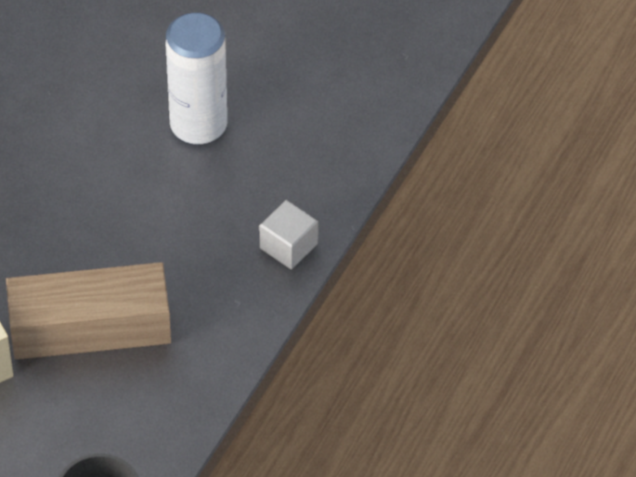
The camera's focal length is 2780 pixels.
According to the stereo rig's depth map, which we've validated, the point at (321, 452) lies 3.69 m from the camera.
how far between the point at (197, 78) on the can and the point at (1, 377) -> About 0.38 m
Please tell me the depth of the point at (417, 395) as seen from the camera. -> About 3.74 m
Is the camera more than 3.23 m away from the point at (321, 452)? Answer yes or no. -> Yes
